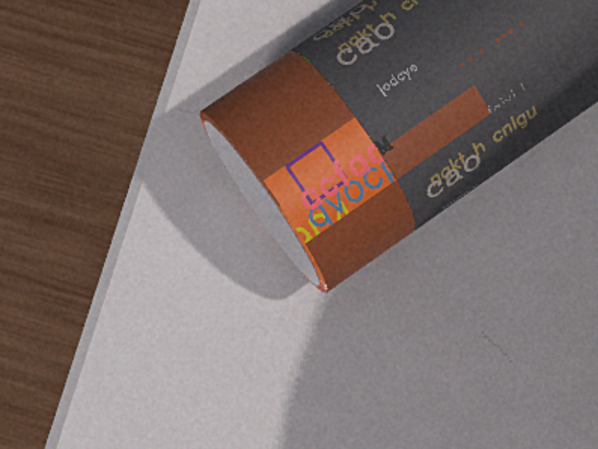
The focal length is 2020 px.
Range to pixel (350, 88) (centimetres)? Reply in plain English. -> The camera sees pixel (350, 88) at a depth of 29 cm.
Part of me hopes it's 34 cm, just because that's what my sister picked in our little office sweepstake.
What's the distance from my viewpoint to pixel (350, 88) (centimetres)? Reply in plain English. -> Along the camera's viewing axis, pixel (350, 88) is 29 cm out.
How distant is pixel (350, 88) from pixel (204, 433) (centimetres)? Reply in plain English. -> The Euclidean distance from pixel (204, 433) to pixel (350, 88) measures 6 cm.
